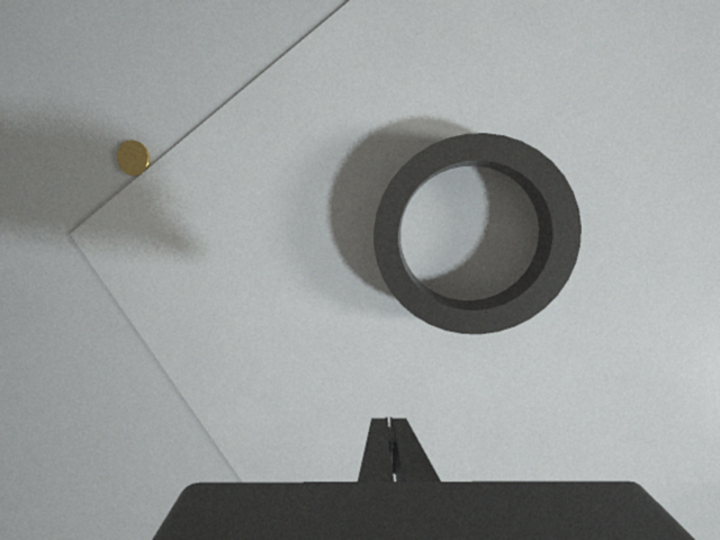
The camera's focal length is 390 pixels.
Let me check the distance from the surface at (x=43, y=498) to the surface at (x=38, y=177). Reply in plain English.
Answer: 24.1 cm or so.
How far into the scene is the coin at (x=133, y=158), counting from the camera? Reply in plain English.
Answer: Approximately 24.8 cm.
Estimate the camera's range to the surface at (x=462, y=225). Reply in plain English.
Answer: Maybe 22.3 cm.
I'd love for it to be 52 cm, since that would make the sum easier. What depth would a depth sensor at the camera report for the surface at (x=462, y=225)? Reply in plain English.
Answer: That's 22.3 cm.
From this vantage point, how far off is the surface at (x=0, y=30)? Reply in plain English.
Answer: Somewhere near 25.1 cm.
